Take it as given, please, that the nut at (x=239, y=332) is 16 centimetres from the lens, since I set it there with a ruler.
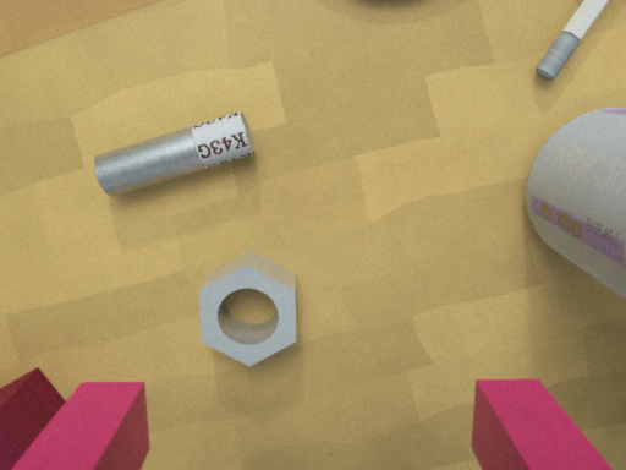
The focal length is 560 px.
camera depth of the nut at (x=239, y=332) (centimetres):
16
